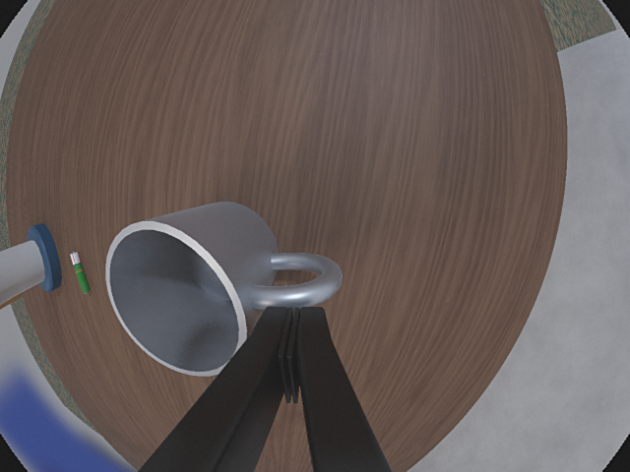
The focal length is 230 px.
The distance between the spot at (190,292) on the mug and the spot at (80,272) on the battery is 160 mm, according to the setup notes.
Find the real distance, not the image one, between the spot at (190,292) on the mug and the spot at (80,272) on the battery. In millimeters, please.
I get 160 mm.
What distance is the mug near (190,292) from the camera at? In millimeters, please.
138 mm from the camera.
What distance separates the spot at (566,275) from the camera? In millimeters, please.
That's 238 mm.
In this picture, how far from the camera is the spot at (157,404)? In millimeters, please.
The camera is 201 mm from the spot at (157,404).
